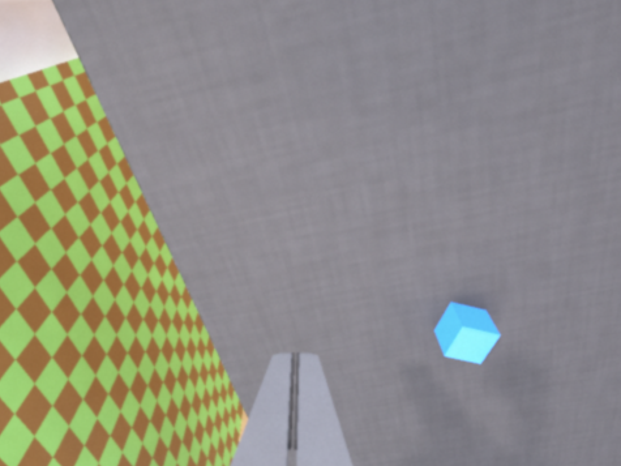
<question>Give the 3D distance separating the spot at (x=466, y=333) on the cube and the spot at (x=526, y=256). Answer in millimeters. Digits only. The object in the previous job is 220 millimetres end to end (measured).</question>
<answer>67</answer>
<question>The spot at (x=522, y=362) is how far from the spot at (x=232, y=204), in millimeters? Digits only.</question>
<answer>264</answer>
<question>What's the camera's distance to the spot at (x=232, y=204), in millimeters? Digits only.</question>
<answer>268</answer>
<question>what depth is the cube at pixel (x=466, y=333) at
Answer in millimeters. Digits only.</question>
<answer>290</answer>
